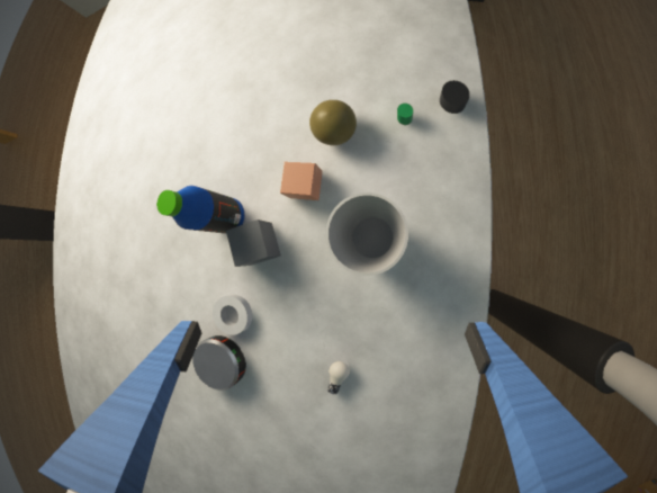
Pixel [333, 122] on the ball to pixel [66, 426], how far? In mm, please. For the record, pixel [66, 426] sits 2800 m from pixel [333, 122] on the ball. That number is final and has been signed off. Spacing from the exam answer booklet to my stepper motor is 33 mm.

Roughly 2769 mm. The 2800 m figure must have the wrong number or unit.

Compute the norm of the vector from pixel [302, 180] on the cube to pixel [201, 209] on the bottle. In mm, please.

134 mm

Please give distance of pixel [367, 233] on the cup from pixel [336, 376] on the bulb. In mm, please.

201 mm

